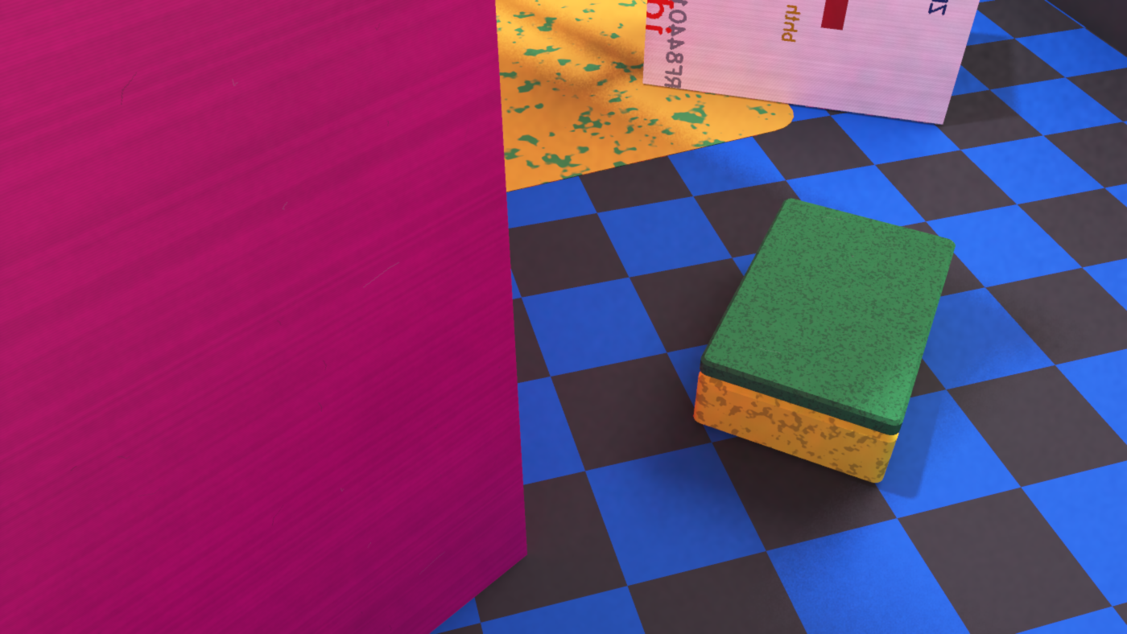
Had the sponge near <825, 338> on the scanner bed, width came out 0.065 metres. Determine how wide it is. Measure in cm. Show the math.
Real span: about 6.5 cm (as stated)
Answer: 6.5 cm
